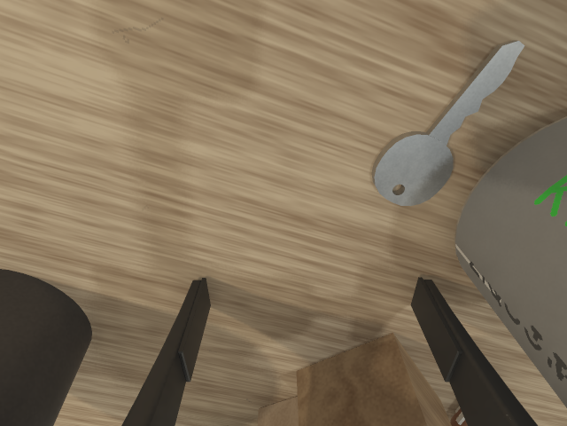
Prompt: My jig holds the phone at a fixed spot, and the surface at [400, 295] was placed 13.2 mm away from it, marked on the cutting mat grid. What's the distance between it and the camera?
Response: I think there's been a mix-up: it looks like 13.2 centimetres, not 13.2 mm.

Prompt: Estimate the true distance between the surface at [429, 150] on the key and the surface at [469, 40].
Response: 3 centimetres

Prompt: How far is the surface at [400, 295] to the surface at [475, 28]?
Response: 9.6 centimetres

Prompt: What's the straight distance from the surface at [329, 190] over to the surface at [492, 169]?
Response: 5 centimetres

